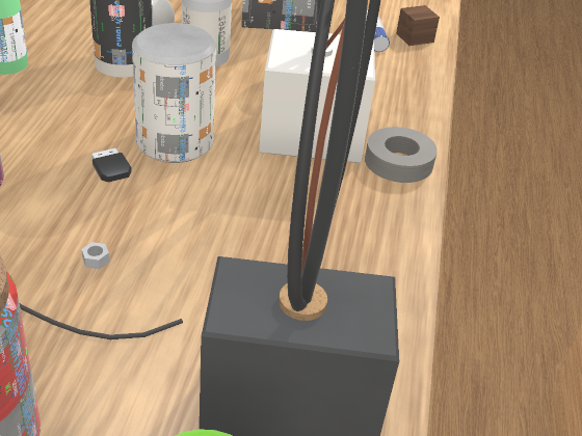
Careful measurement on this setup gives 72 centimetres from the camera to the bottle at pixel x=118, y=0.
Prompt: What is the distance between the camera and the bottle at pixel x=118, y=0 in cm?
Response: 72 cm

